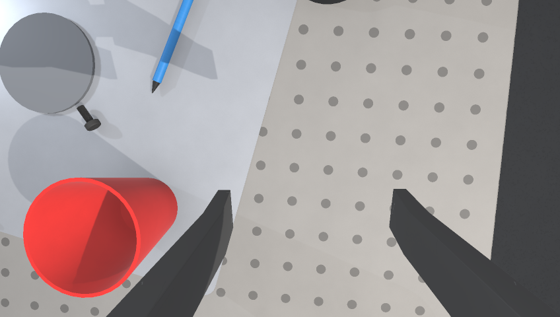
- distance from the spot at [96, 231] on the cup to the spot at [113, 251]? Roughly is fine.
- 0.03 m
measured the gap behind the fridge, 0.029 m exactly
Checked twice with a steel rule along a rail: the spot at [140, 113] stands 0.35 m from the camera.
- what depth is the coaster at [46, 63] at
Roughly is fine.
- 0.35 m
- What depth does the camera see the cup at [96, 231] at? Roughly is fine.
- 0.32 m
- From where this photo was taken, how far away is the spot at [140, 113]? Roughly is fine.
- 0.35 m
